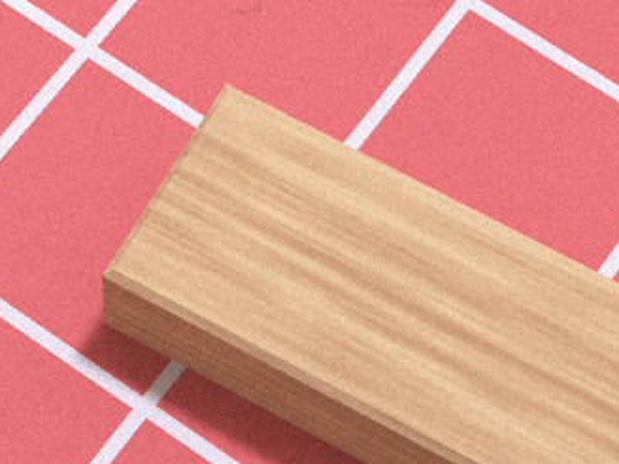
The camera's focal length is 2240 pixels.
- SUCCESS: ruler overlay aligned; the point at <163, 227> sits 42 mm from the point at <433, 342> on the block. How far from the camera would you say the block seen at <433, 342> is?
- 317 mm
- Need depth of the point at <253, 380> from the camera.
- 323 mm
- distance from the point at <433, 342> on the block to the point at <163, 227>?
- 42 mm
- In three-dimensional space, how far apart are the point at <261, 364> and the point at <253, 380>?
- 7 mm
